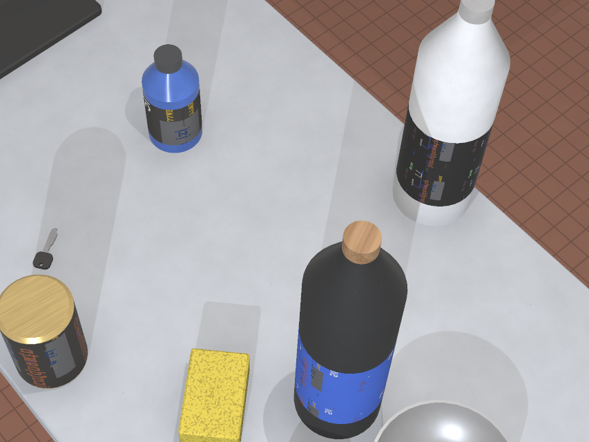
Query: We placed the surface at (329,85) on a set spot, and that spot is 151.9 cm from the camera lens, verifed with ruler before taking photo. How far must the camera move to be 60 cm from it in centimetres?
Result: 91.9
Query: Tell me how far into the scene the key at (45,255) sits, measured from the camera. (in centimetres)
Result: 135.8
